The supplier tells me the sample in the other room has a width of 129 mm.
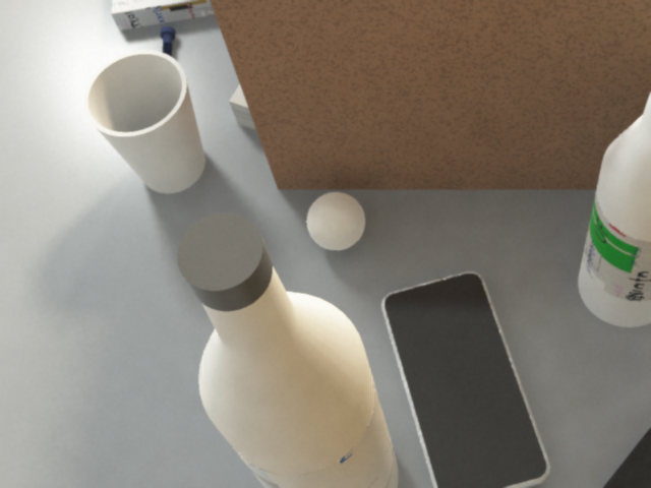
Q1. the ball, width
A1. Close to 38 mm.

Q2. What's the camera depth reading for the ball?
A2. It's about 626 mm away.

